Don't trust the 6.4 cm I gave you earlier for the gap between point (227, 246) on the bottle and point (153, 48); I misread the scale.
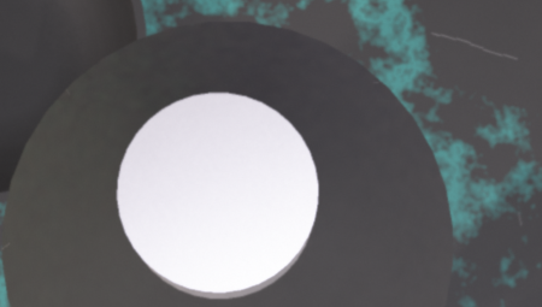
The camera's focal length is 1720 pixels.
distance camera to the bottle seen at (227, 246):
25.6 cm.
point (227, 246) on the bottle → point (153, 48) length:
8.4 cm.
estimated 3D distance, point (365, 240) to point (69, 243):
5.2 cm.
